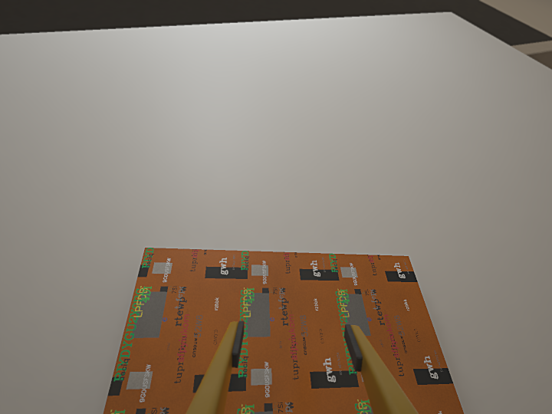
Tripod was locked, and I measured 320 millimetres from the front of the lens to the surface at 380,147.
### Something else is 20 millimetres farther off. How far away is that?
340 millimetres

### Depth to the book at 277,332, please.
175 millimetres

